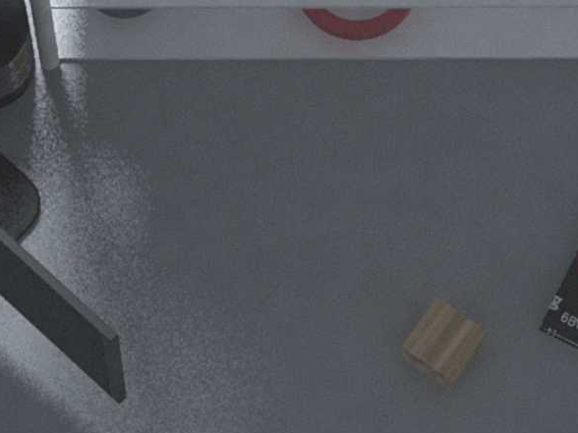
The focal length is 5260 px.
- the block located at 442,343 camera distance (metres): 4.05
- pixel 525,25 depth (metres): 4.14
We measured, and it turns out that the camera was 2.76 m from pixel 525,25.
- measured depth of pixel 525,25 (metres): 2.76
